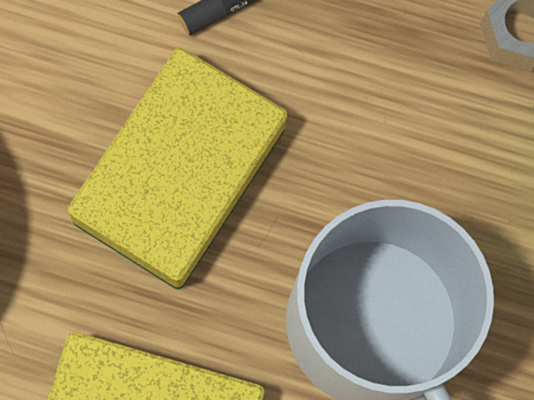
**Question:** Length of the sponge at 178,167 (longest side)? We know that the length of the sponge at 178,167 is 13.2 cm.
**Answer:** The longest visible dimension of the sponge at 178,167 is 13.2 cm.

